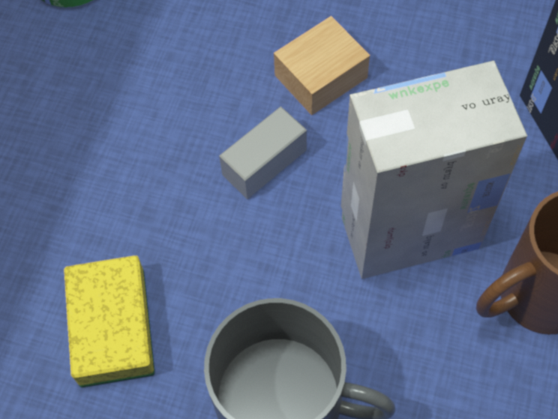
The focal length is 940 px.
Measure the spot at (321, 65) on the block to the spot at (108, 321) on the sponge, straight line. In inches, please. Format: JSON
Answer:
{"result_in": 10.6}
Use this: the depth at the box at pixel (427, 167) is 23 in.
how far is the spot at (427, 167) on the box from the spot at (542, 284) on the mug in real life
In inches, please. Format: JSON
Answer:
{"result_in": 5.1}
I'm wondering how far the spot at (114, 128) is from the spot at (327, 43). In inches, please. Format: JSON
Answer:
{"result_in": 7.6}
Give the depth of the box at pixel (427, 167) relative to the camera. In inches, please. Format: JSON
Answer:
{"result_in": 23}
